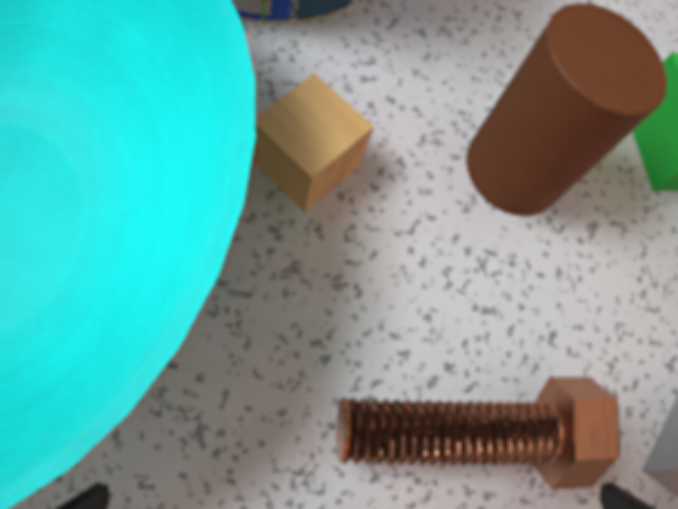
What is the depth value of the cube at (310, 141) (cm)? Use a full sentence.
The depth of the cube at (310, 141) is 14.8 cm.

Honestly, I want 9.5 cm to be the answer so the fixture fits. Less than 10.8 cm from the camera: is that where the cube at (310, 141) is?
no

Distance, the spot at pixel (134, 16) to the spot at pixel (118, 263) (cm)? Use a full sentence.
Measured in 3D, the distance from the spot at pixel (134, 16) to the spot at pixel (118, 263) is 6.4 cm.

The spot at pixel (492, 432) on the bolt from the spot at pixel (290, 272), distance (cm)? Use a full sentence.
From the spot at pixel (492, 432) on the bolt to the spot at pixel (290, 272) it is 6.5 cm.

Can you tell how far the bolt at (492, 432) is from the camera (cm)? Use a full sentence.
The bolt at (492, 432) has a depth from the camera of 13.2 cm.

